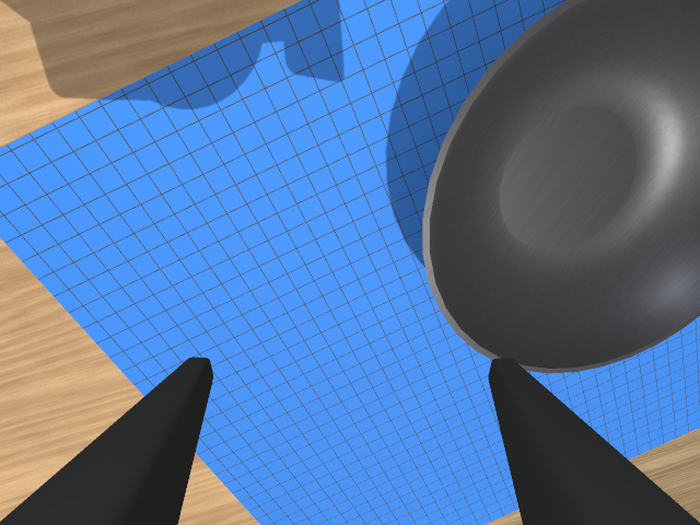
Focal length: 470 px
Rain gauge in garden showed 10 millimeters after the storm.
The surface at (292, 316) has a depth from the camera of 244 millimeters.
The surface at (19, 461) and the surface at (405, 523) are 249 millimeters apart.
